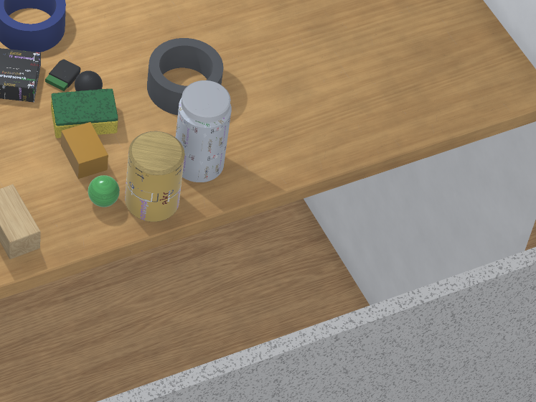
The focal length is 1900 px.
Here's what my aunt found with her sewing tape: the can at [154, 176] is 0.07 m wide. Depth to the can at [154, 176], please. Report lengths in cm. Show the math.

Physical size = 7.0 cm (given)
Opposite edges: (127, 174), (181, 178)
Size in the image = √((181 − 127)² + (178 − 174)²) = 54 px
Depth = focal length × physical size ÷ size in the image = 1900 × 7.0 ÷ 54 = 246.3 cm
